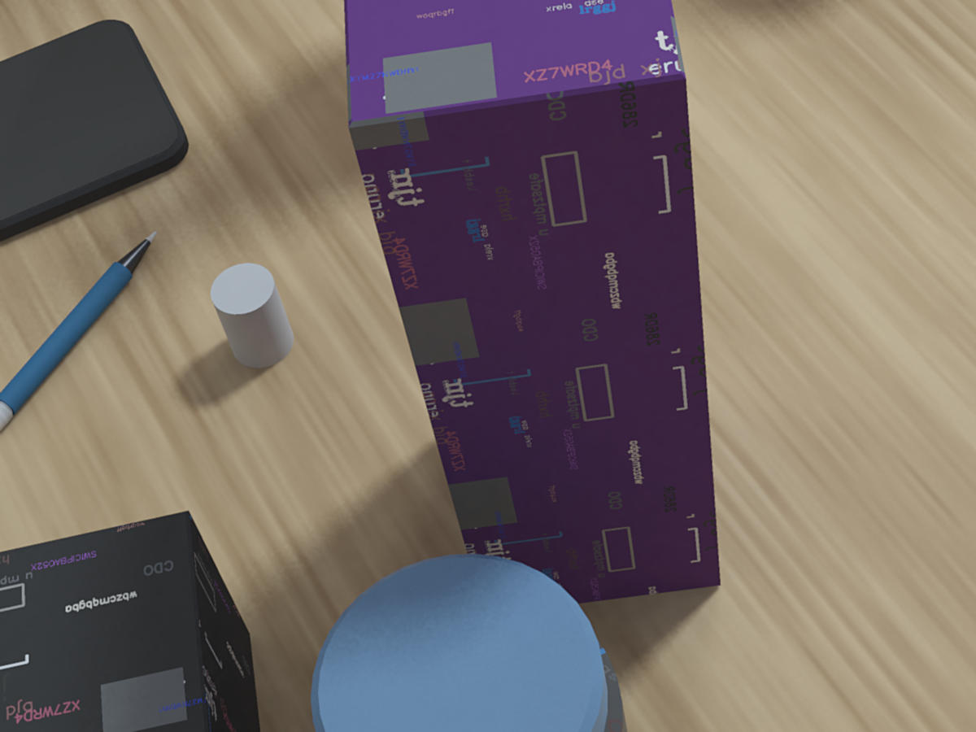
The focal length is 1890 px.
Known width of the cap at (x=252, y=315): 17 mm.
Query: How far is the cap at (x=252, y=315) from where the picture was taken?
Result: about 503 mm
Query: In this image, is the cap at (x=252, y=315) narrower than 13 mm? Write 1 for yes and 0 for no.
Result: 0
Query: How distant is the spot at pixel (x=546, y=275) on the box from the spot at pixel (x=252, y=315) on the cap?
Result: about 160 mm
